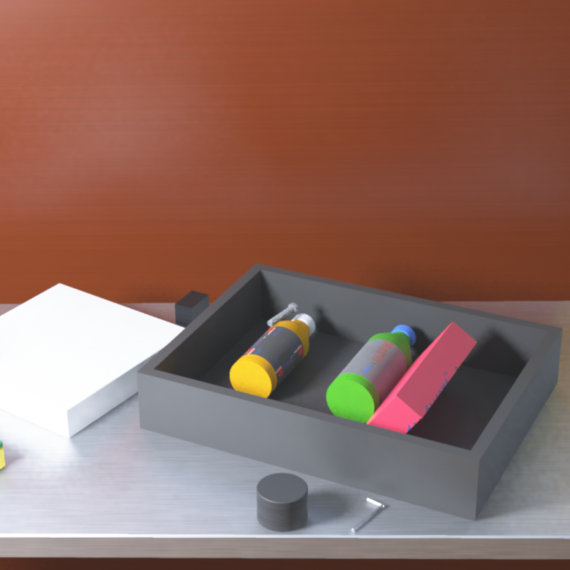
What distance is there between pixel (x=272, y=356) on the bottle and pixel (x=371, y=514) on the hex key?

around 0.26 meters

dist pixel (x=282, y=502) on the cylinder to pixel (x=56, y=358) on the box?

around 0.39 meters

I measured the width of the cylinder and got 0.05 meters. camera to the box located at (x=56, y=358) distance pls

around 1.65 meters

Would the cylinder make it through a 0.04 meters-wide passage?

nope

